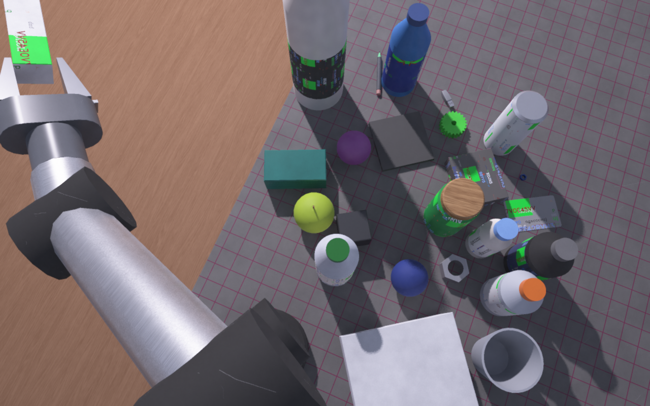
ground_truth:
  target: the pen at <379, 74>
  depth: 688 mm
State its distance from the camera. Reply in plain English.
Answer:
According to the information above, 688 mm.
